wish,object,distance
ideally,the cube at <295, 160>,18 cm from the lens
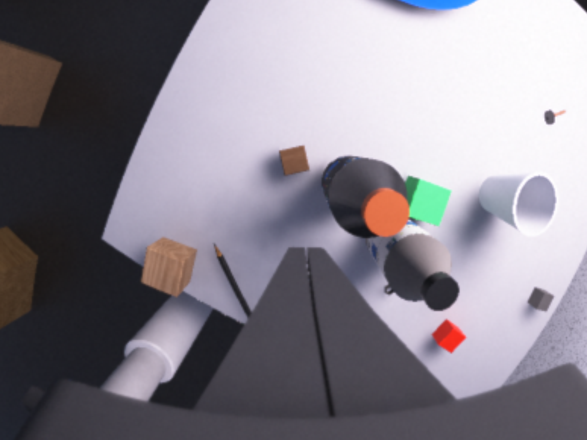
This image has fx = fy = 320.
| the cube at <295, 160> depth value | 36 cm |
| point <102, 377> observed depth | 131.7 cm |
